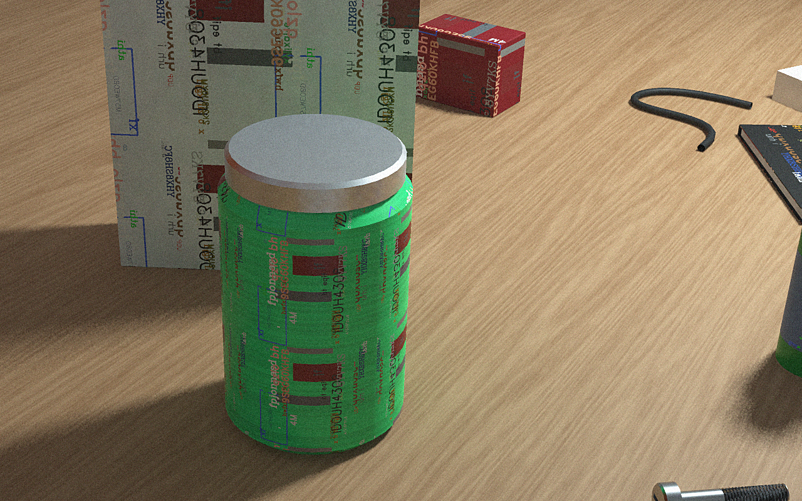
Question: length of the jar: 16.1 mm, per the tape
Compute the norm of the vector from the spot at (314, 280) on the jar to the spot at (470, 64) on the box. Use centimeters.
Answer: 46.9 cm

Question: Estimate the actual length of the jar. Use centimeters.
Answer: 16.1 mm can't be right. It looks like about 16.1 cm.

